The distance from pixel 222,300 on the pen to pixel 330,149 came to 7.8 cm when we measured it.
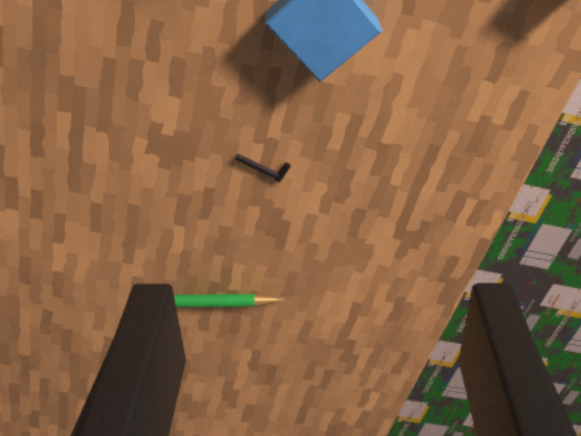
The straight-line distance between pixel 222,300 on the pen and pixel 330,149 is 7.8 cm.
